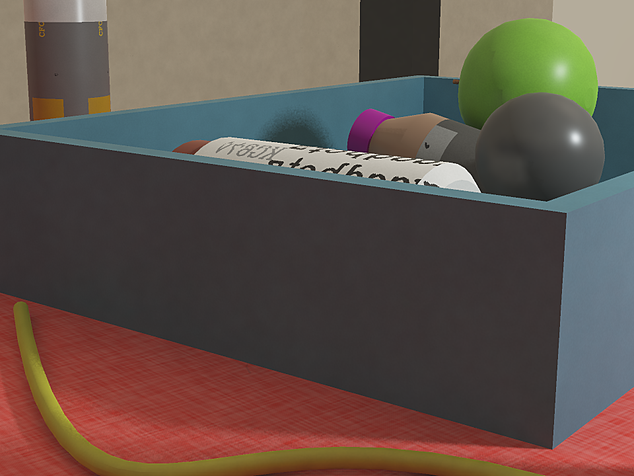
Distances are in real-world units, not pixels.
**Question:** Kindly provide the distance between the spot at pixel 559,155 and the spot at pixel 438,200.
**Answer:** Roughly 5.1 inches in a straight line.

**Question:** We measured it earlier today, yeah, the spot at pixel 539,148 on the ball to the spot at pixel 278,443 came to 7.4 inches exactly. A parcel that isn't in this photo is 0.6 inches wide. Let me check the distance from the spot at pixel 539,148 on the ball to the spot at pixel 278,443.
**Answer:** 7.4 inches

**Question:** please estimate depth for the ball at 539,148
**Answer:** The depth is 17.6 inches.

